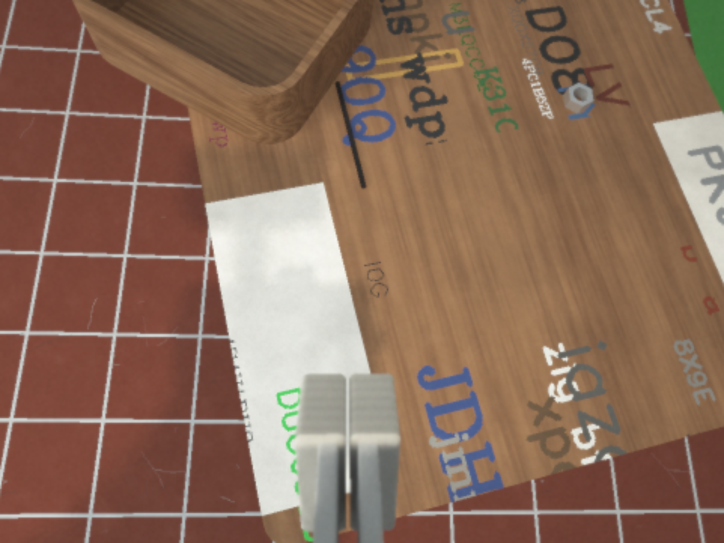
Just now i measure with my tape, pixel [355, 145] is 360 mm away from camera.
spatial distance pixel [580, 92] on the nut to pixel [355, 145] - 160 mm
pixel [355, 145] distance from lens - 360 mm
